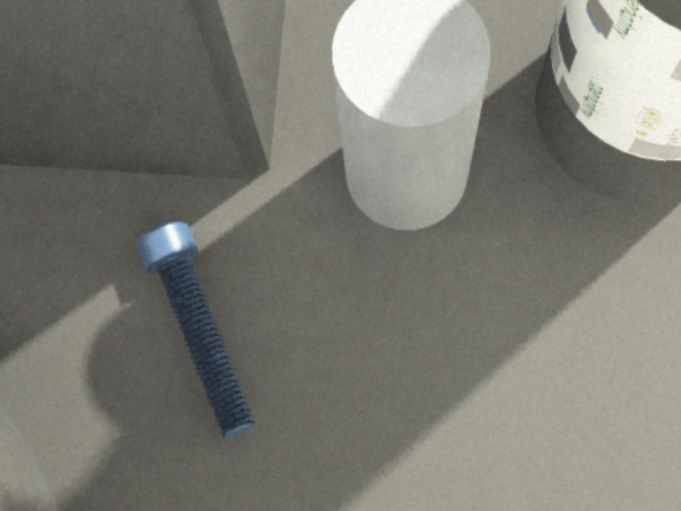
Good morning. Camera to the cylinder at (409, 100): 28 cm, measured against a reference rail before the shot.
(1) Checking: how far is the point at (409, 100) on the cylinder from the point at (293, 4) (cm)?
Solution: 11.5
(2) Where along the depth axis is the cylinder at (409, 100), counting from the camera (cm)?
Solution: 28
